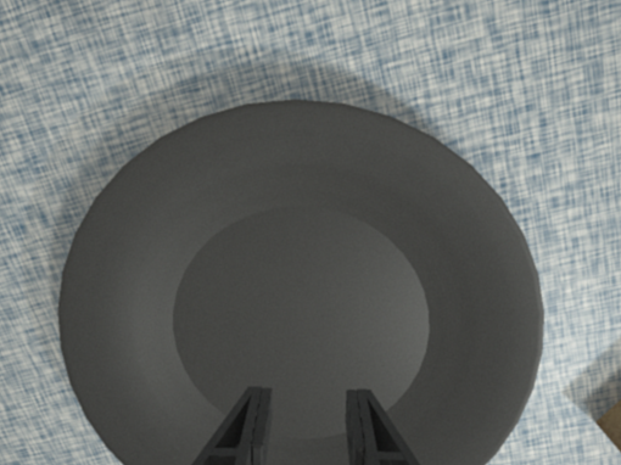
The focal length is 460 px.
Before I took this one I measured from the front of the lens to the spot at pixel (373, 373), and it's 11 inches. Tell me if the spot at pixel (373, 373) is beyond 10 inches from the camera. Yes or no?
Yes
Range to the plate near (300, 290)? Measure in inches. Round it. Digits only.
10
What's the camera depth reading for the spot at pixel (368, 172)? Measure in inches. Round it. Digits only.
9
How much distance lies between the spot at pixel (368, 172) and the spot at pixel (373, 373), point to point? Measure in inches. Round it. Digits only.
5
